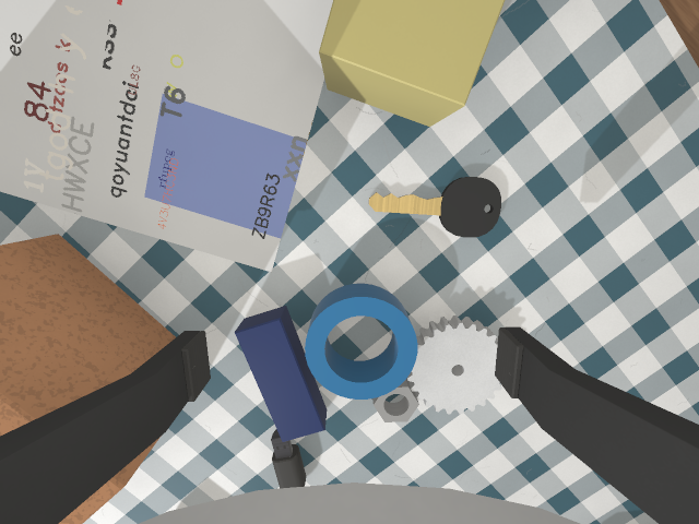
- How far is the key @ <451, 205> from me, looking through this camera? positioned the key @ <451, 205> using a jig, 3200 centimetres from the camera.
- 3200 centimetres can't be right. It looks like about 15.3 centimetres.
